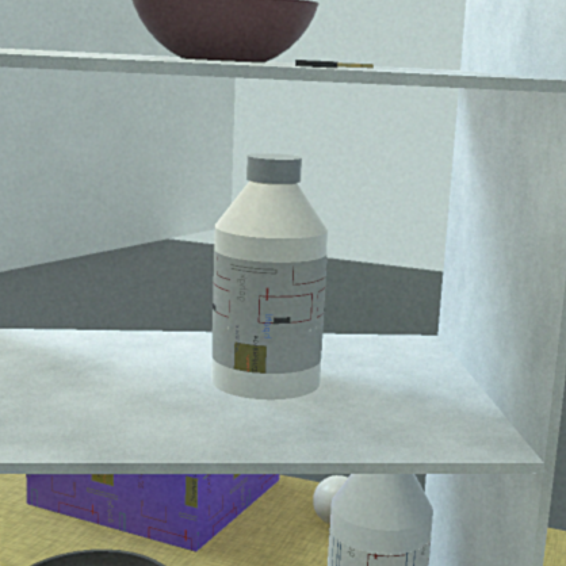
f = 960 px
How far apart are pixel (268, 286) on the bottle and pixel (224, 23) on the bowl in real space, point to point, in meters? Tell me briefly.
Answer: Approximately 0.136 m.
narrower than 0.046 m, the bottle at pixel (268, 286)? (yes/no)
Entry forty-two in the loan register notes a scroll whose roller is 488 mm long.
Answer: no
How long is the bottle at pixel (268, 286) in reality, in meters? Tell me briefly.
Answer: Around 0.132 m, longest side.
